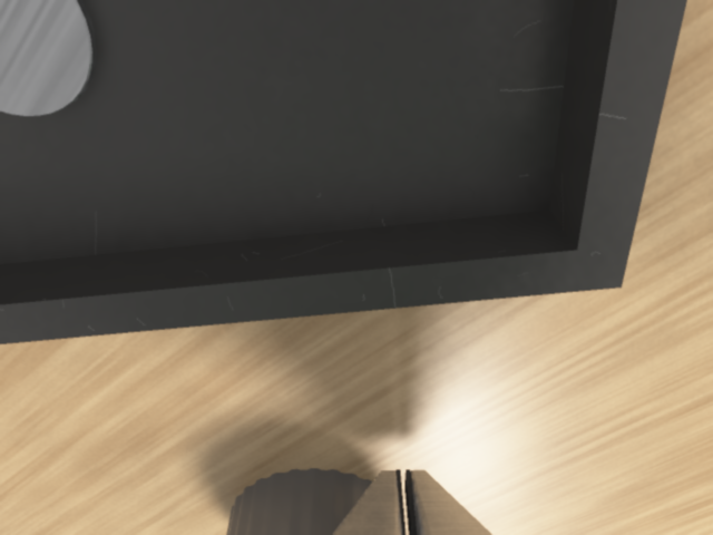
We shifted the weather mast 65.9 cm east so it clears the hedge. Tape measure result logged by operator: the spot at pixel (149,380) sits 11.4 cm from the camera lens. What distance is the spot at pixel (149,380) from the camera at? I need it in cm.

11.4 centimeters.

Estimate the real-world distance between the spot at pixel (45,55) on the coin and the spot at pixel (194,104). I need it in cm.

2 centimeters.

